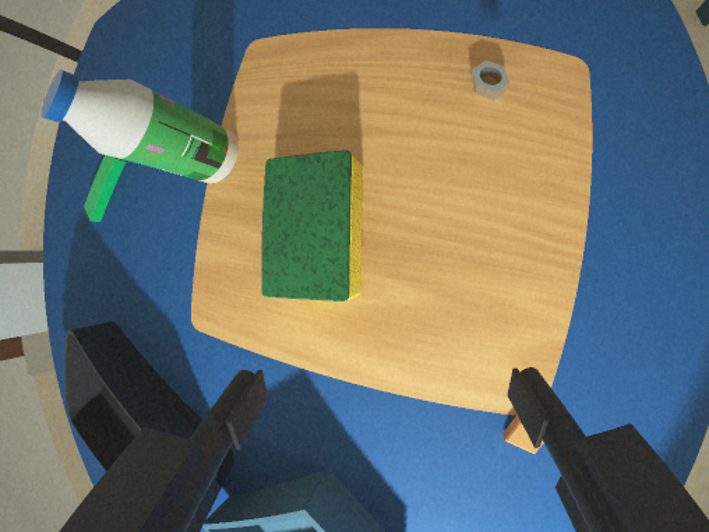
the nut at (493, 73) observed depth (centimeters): 19.1
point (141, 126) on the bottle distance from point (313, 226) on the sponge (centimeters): 13.7
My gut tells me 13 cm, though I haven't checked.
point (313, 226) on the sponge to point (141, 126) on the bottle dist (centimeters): 13.7
